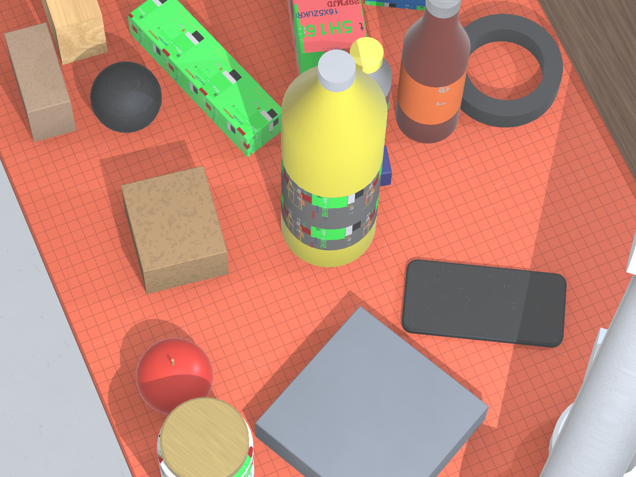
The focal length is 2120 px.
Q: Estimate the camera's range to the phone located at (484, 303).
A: 6.3 ft.
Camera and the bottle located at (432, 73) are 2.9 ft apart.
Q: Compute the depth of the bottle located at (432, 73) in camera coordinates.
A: 2.9 ft.
